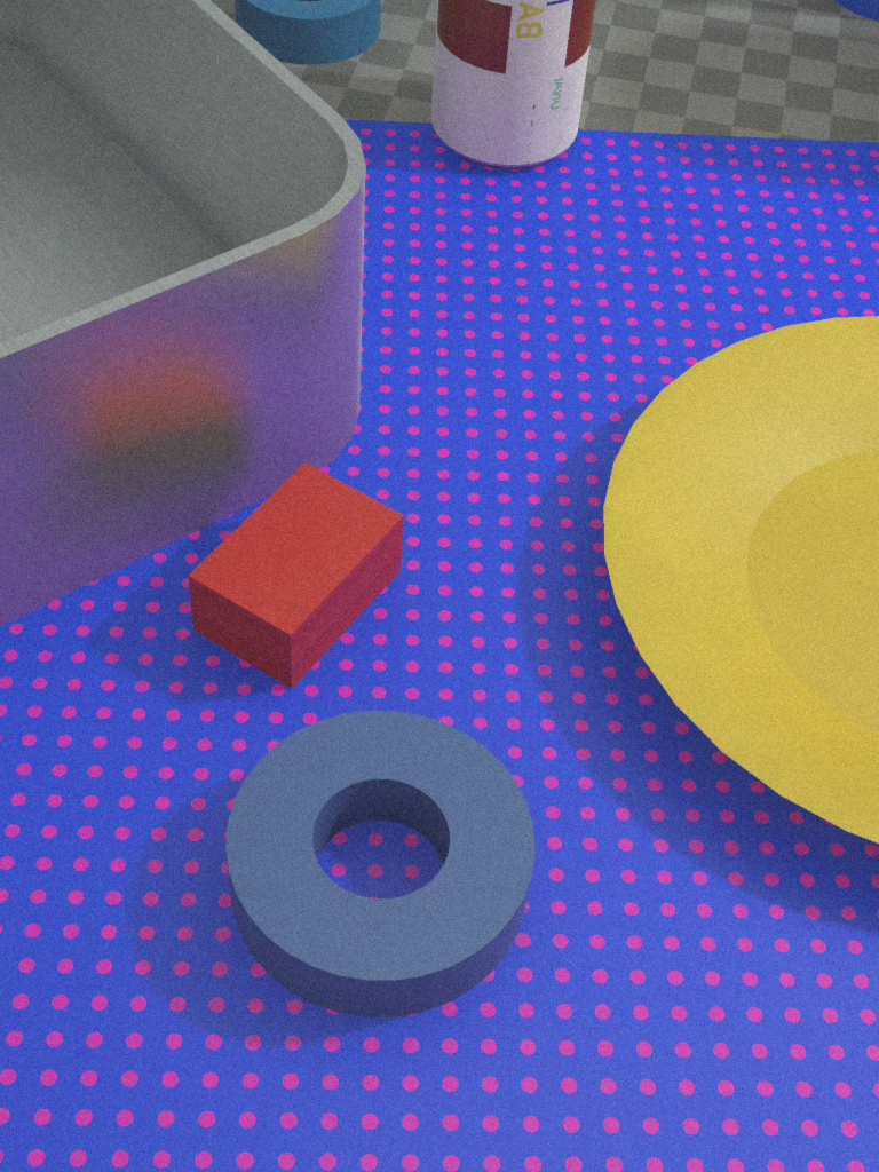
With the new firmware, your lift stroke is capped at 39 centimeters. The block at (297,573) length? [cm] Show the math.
Distance: about 43.3 cm
Endpoints: (225, 648), (365, 495)
Size in pixels = sqrt((365 - 225)^2 + (648 - 495)^2) = 207 px
Focal length: about 1620 px
Real size = distance * size in pixels / focal length = 43.3 * 207 / 1620 = 5.5 cm
